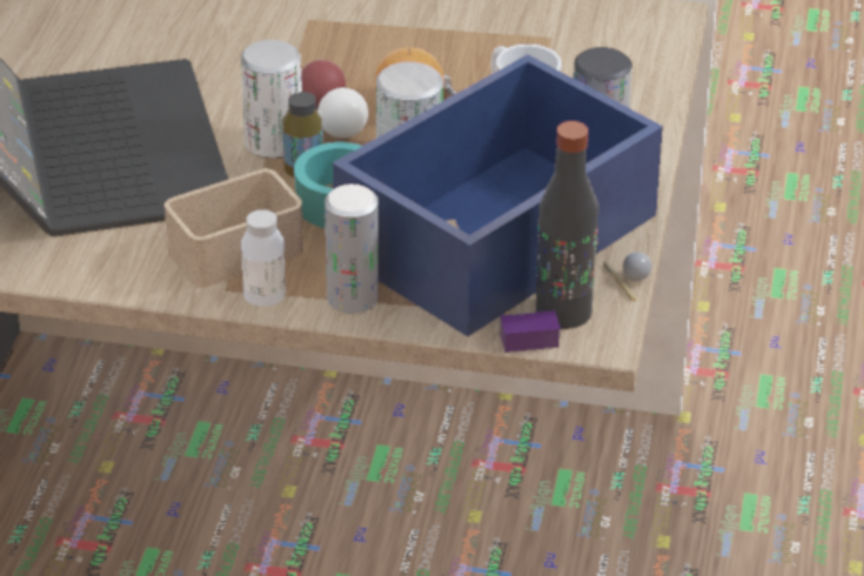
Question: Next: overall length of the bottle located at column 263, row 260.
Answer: 0.1 m

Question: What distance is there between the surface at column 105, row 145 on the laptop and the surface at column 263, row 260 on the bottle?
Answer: 0.34 m

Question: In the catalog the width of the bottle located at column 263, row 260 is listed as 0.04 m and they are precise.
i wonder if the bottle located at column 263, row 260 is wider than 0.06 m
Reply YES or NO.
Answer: NO

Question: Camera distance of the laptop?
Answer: 2.64 m

